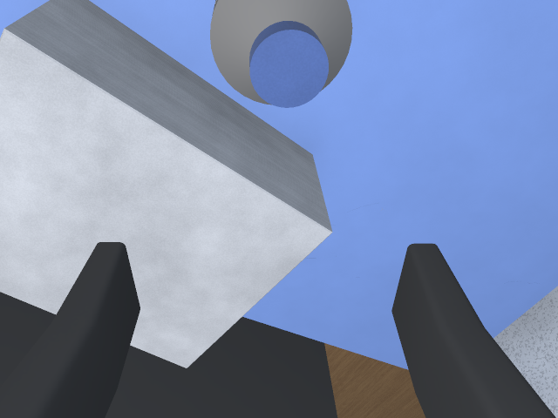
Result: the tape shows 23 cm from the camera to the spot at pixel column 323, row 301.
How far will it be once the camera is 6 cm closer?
17 cm
